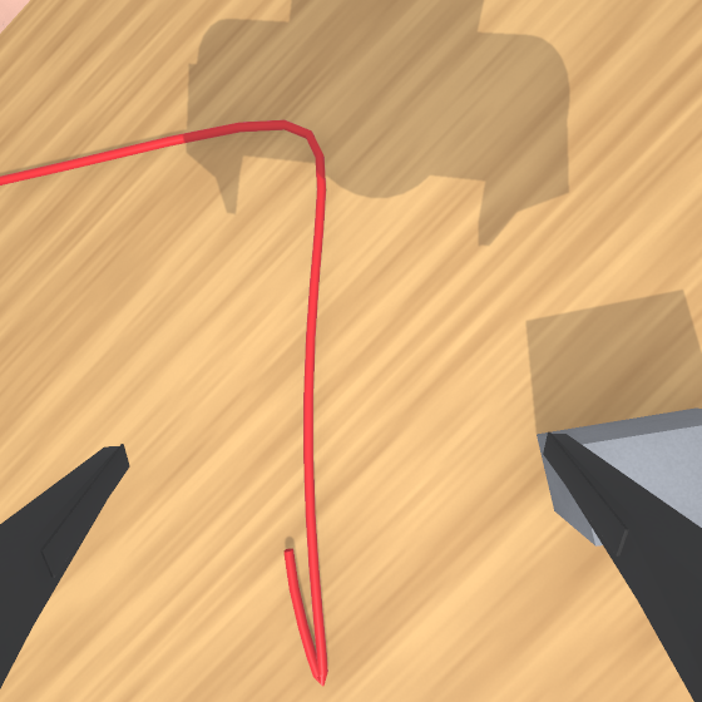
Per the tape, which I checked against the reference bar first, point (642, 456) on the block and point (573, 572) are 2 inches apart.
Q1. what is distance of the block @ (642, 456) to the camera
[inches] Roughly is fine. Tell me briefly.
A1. The camera sees the block @ (642, 456) at a depth of 4 inches.

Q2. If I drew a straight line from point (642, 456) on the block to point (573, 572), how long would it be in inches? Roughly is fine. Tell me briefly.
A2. The Euclidean distance from point (642, 456) on the block to point (573, 572) measures 2 inches.

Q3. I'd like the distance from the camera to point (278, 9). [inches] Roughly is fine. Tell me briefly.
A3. The distance from the camera to point (278, 9) is 7 inches.

